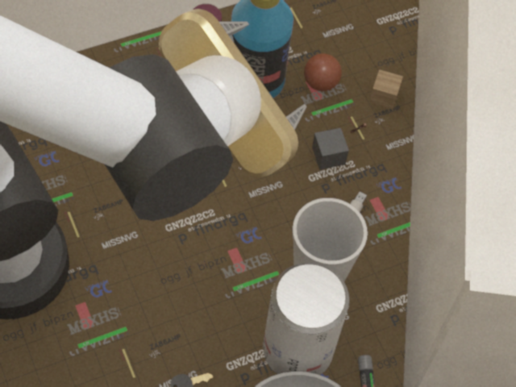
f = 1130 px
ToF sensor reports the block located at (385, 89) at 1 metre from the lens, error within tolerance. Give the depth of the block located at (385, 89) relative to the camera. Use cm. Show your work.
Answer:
Depth ≈ 100.0 cm, as given
No estimate is needed, so the answer is 100.0 cm.
